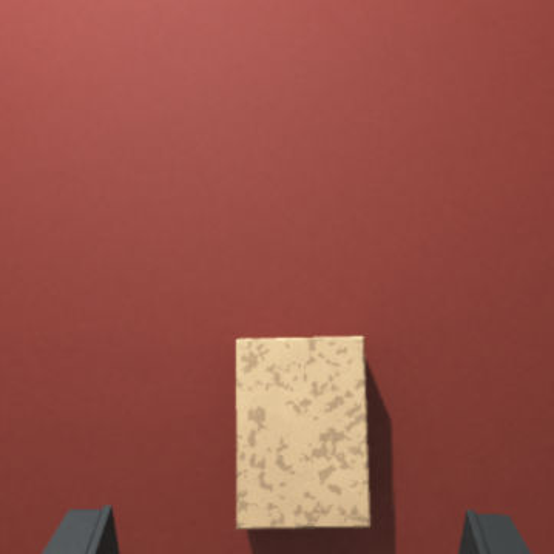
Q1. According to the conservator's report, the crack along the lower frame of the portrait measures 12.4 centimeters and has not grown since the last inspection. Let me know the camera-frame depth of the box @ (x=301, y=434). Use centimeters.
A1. around 25.4 centimeters

